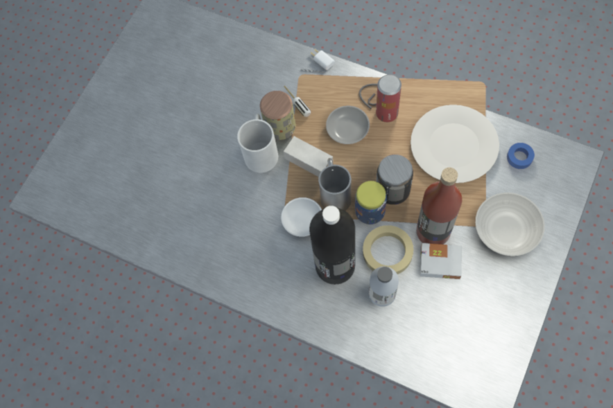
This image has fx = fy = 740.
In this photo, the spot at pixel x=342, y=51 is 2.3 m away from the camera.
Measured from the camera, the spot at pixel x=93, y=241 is 1.4 m away.
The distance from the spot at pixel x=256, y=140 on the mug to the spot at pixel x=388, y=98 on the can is 0.3 m.
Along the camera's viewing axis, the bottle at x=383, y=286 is 1.2 m out.
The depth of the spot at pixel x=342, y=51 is 2.3 m.
